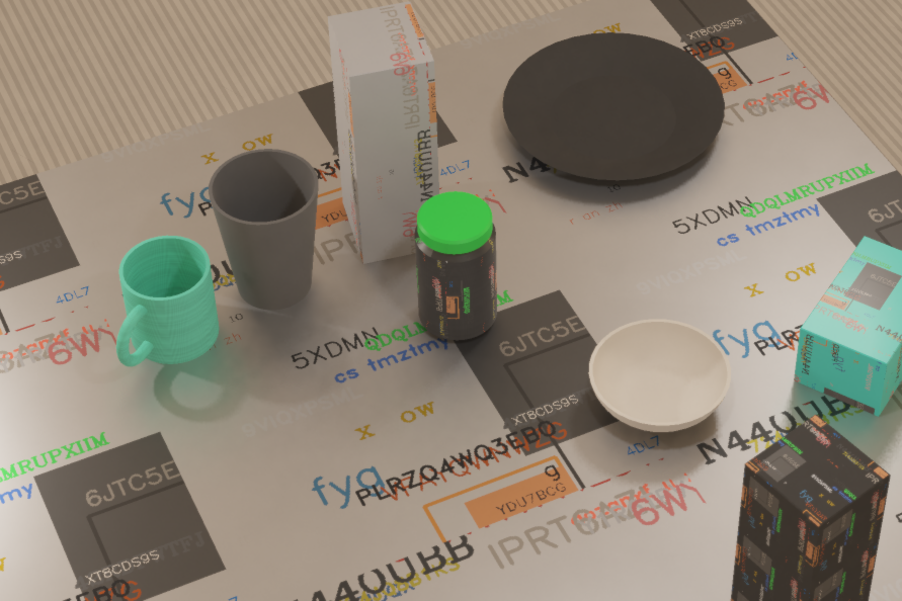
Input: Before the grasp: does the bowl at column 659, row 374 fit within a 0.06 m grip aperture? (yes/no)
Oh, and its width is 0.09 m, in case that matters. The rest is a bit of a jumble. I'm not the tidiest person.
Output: No
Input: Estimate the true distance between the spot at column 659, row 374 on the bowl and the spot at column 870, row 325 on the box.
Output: I get 0.14 m.
